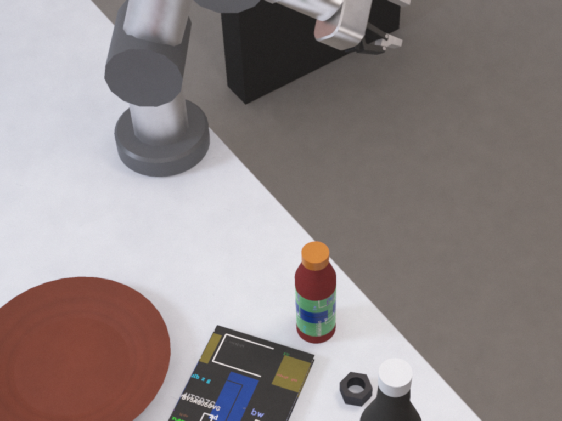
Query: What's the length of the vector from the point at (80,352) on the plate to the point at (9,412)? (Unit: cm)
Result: 11 cm.
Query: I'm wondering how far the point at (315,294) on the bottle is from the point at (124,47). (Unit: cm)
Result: 37 cm.
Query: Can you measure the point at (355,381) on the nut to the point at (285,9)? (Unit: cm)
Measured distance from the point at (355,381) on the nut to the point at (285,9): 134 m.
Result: It looks closer to 134 cm, so I'd double-check that 134 m.
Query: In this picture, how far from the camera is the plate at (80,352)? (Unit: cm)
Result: 128 cm.
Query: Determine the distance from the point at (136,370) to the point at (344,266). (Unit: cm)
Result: 103 cm.
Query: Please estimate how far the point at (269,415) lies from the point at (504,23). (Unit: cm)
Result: 174 cm.
